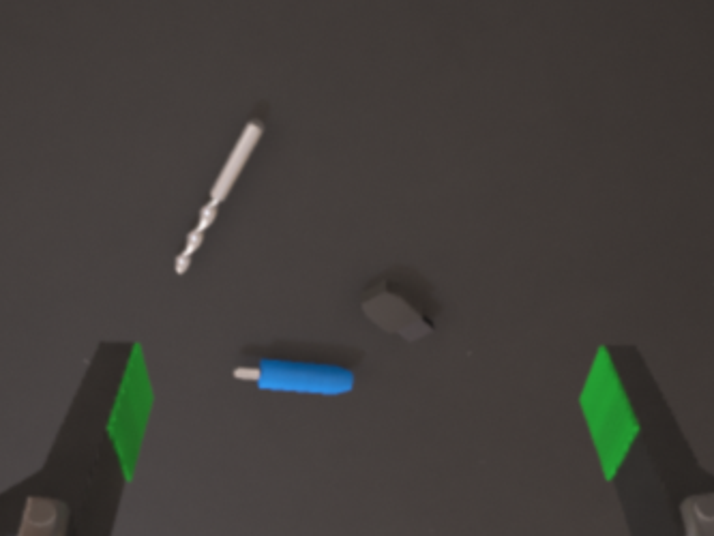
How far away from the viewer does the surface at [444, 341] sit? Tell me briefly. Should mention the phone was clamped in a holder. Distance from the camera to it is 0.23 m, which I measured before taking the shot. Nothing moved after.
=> Depth: 0.23 m.
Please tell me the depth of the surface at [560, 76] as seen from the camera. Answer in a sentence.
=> The depth is 0.15 m.
